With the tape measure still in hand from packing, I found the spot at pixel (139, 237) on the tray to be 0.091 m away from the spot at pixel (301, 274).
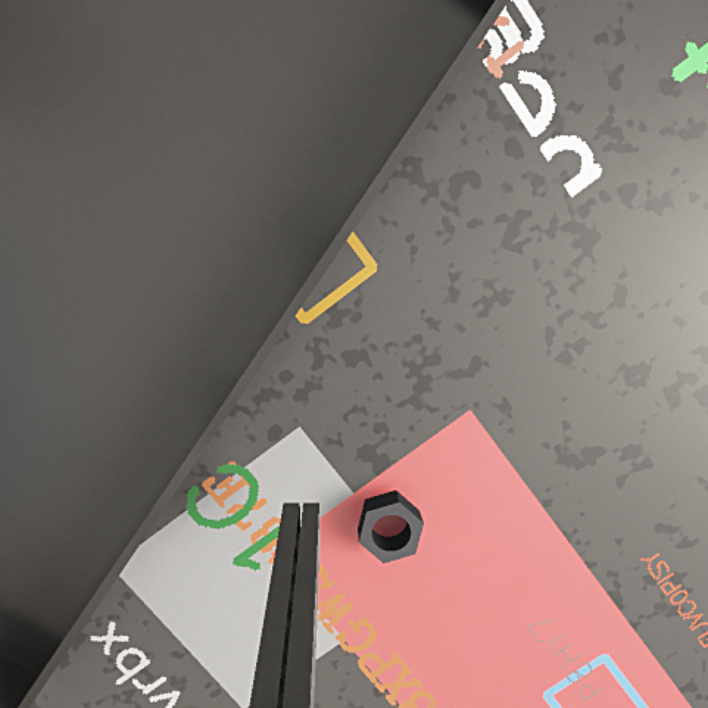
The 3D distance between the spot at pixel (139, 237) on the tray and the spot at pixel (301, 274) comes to 0.091 m.
